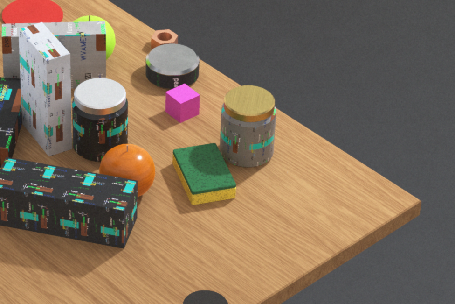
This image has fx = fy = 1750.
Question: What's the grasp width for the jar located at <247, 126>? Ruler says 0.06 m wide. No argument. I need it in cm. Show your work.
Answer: True size ≈ 6.0 cm (your figure)
So the width is 6.0 cm.
